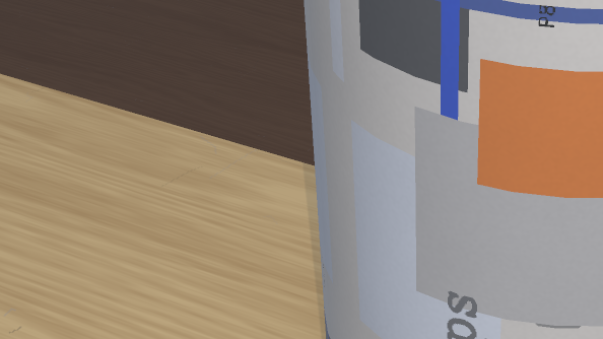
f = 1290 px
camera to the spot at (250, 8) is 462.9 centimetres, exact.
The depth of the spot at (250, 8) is 462.9 centimetres.
